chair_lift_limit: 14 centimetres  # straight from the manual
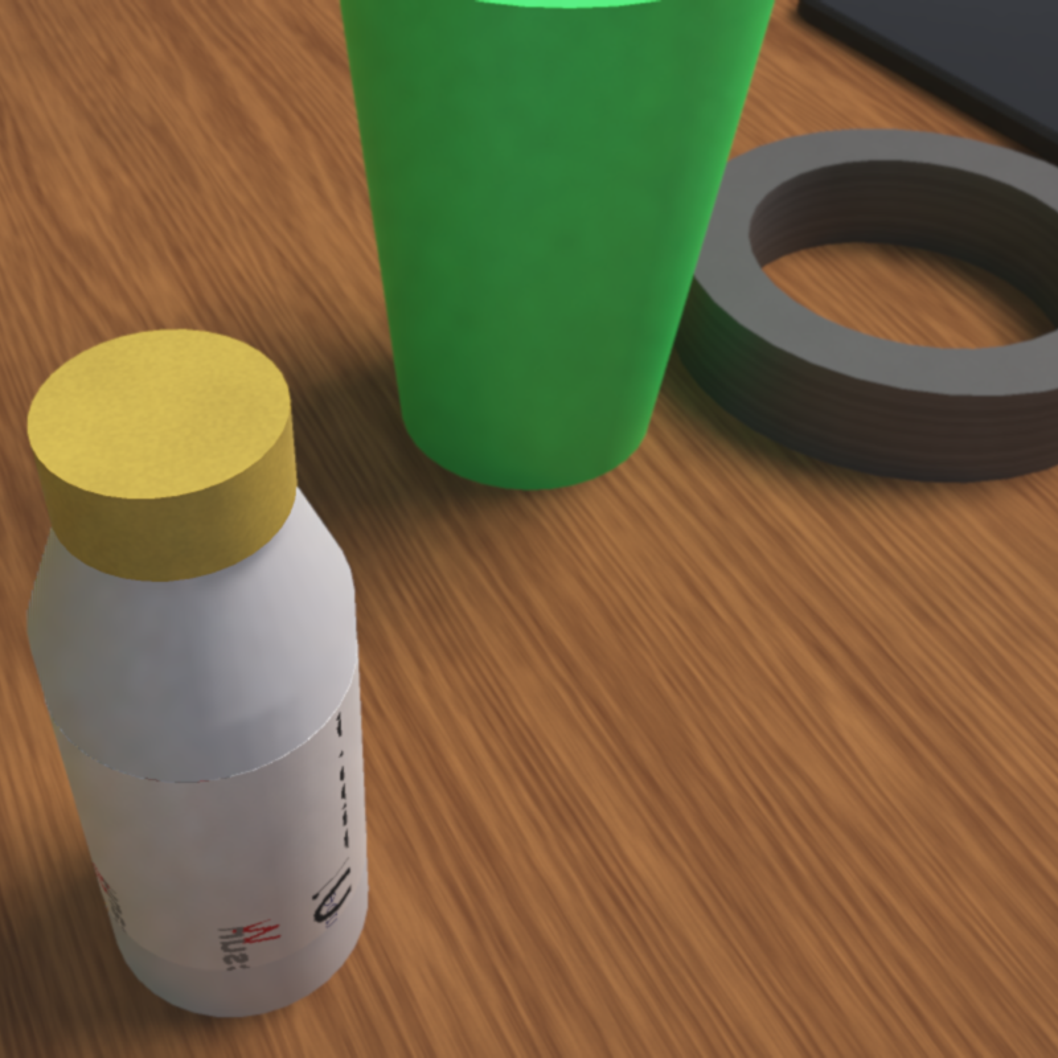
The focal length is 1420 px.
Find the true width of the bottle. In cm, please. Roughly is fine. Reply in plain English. About 4 centimetres across.
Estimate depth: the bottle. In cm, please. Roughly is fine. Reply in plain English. Maybe 17 centimetres.
